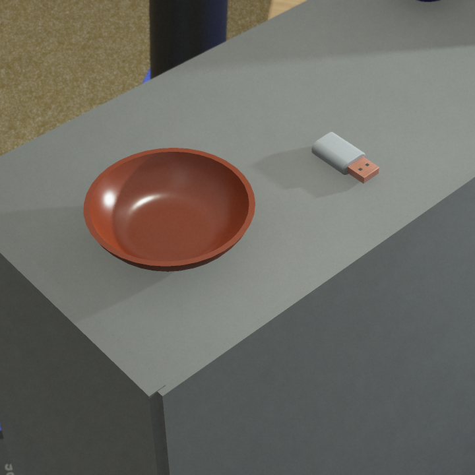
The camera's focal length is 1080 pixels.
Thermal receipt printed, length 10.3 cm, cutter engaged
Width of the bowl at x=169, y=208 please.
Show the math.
Distance: about 51.9 cm
Edges: (84, 209), (254, 209)
Size in pixels = 254 - 84 = 170 px
Real size = distance * size in pixels / focal length = 51.9 * 170 / 1080 = 8.2 cm
